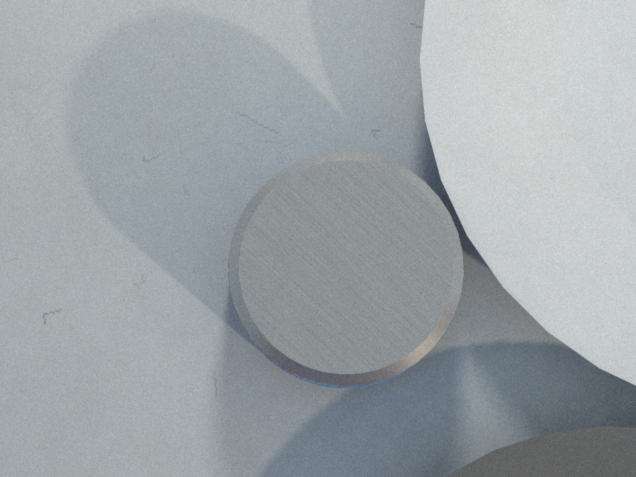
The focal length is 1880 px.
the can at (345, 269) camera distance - 673 millimetres
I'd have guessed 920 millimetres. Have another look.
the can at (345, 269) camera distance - 673 millimetres
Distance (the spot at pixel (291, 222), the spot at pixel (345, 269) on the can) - 26 millimetres
